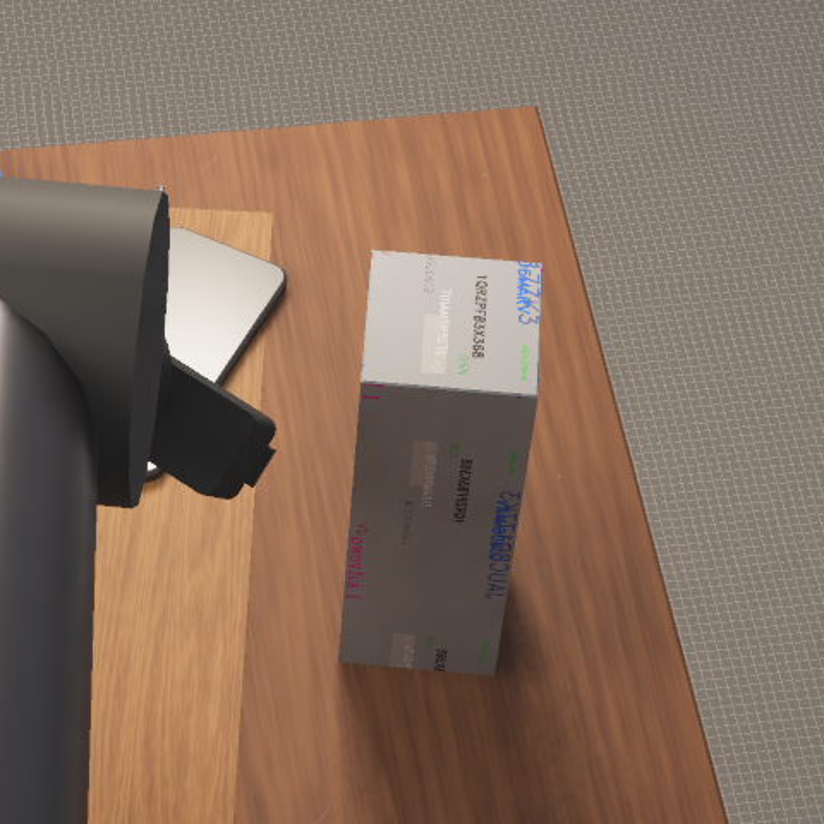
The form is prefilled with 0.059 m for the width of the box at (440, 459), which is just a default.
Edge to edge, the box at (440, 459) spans 0.069 m.
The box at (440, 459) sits 1.193 m from the camera.
